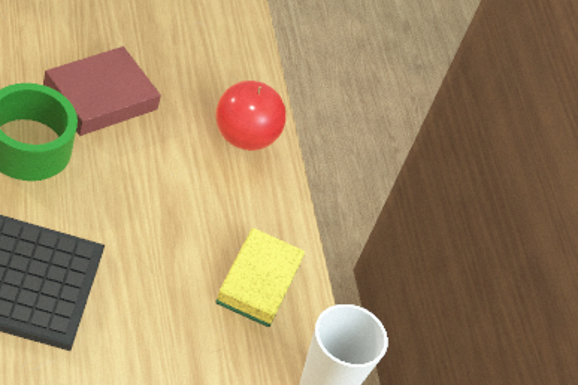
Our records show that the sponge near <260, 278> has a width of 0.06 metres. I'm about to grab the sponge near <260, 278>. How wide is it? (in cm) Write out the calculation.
Real size ≈ 6.0 cm (from the question)
Answer: 6.0 cm
